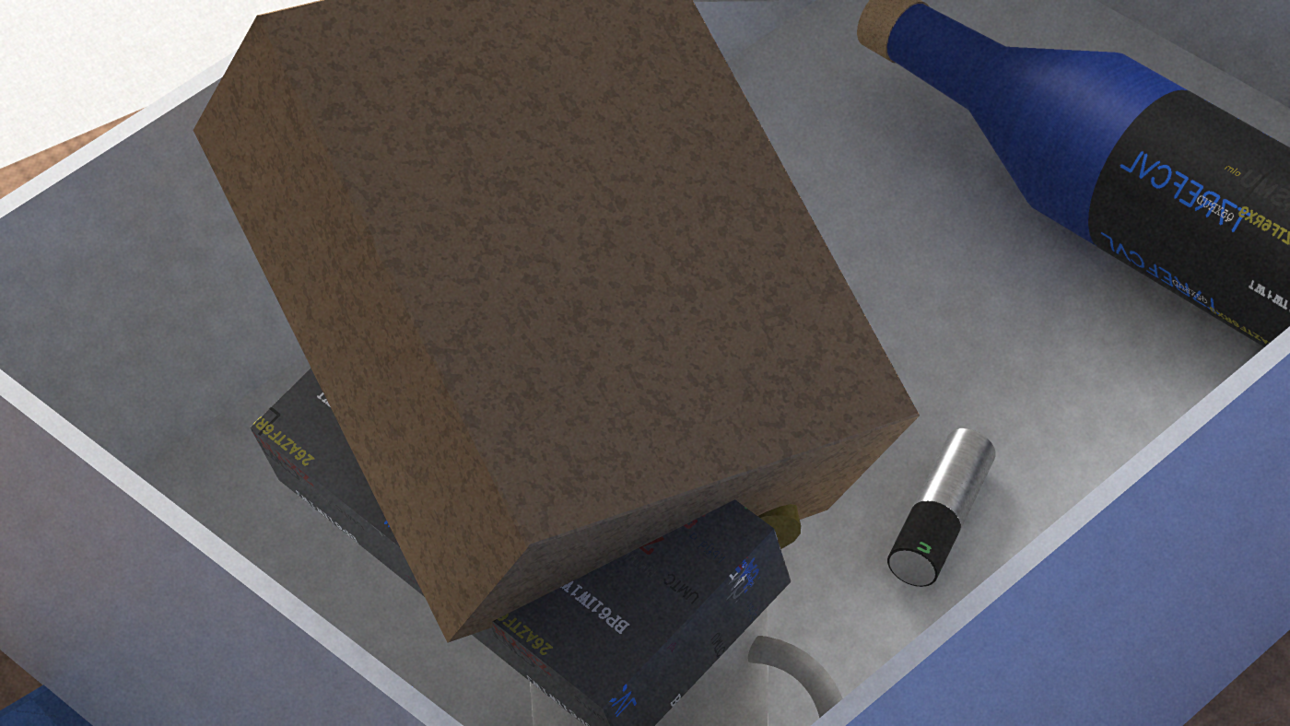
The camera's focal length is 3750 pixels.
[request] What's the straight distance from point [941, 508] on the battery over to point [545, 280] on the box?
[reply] 0.27 m.
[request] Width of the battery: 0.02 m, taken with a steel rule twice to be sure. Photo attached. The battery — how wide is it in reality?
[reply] 0.02 m.
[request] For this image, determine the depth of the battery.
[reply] 1.43 m.
